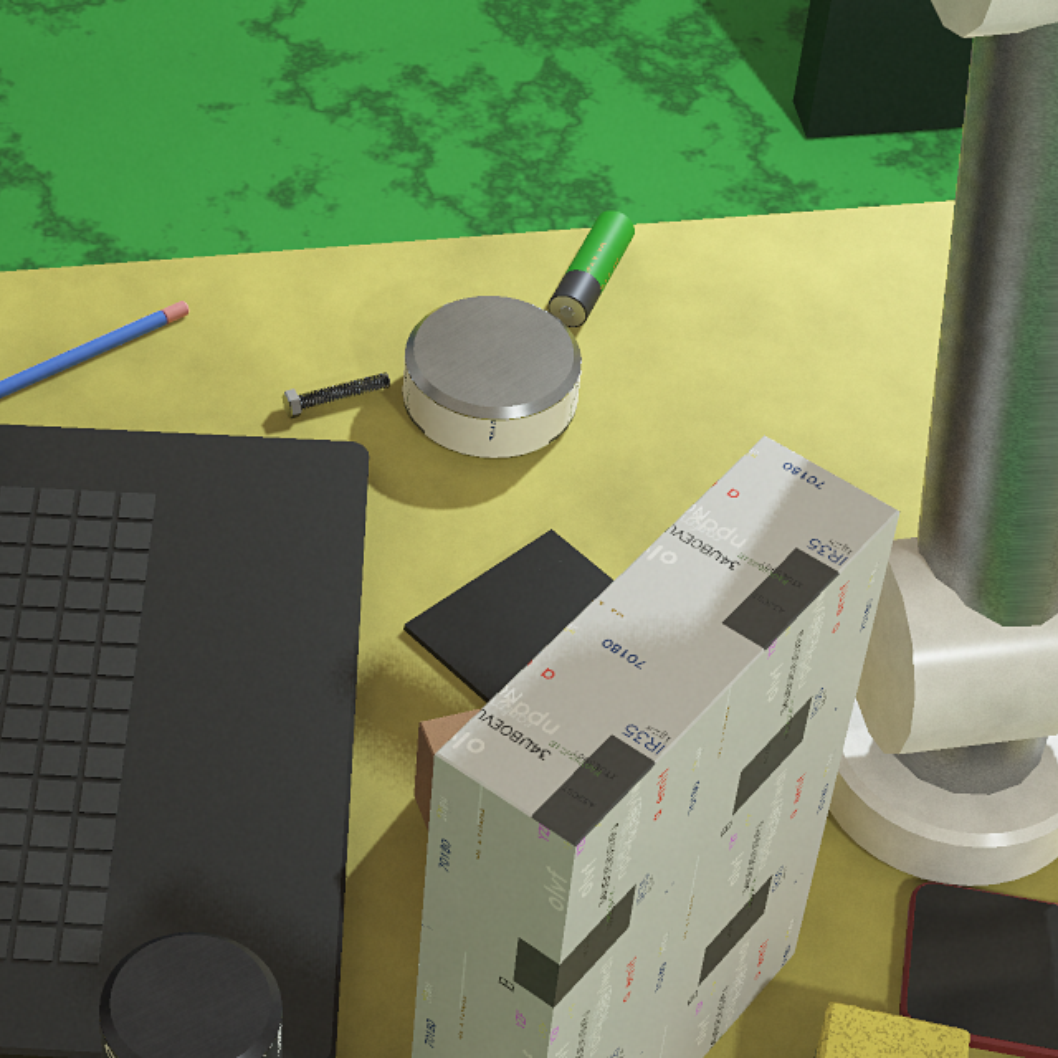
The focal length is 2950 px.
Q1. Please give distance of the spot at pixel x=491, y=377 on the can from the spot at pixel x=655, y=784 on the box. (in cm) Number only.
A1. 47.1

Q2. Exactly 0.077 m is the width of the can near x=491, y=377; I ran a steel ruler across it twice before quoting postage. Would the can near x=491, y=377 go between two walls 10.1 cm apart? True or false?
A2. true

